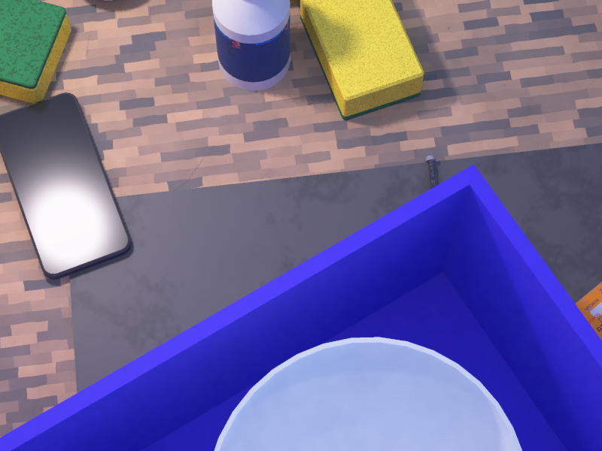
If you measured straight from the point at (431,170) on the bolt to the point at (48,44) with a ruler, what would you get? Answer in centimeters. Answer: ~31.5 centimeters
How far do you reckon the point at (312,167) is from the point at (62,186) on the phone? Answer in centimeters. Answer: ~19.4 centimeters
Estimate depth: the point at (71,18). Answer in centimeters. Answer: ~110.4 centimeters
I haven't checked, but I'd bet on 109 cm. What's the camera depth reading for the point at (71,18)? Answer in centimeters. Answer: ~110.4 centimeters
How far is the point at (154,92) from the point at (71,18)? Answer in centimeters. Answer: ~9.8 centimeters
